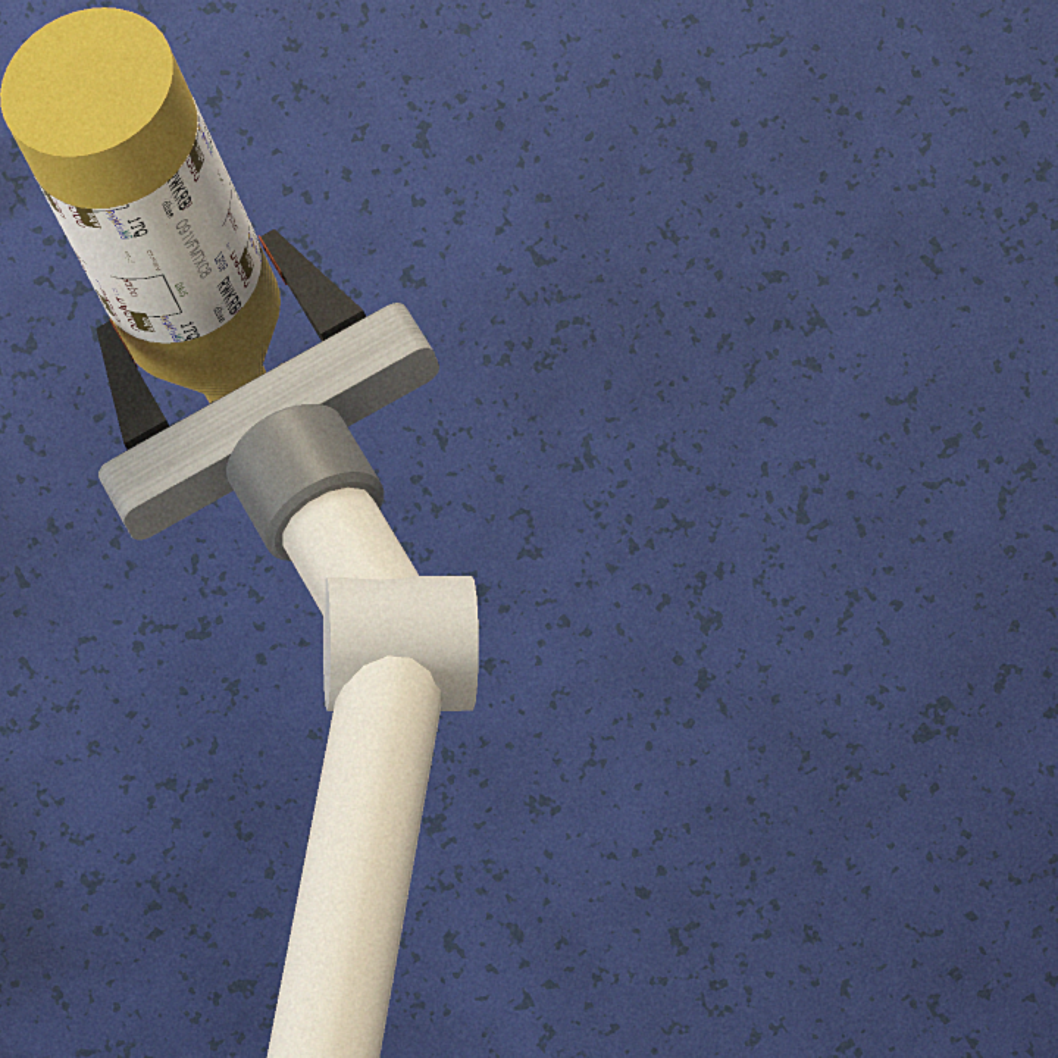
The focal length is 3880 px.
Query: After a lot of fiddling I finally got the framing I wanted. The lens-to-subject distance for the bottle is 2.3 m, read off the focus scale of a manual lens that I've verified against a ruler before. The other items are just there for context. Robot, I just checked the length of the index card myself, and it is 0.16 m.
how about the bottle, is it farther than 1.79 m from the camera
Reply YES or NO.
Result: YES
